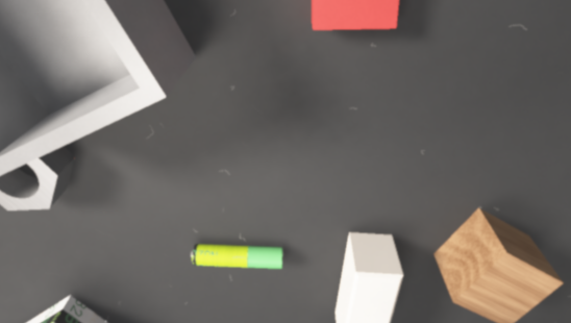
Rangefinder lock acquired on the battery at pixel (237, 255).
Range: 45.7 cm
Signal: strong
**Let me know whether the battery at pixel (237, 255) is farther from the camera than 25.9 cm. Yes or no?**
Yes

